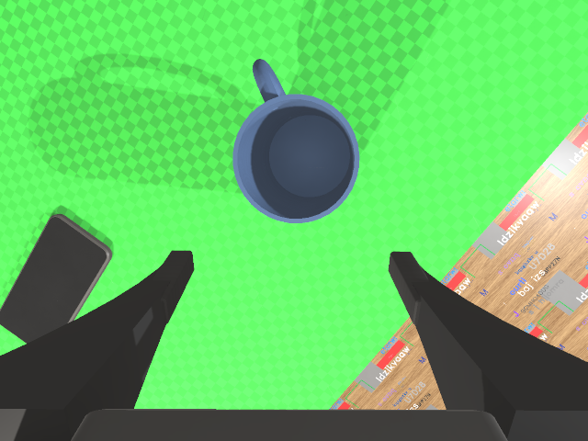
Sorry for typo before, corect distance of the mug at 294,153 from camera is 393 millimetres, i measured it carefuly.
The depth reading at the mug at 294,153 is 393 millimetres.
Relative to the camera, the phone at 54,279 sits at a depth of 451 millimetres.
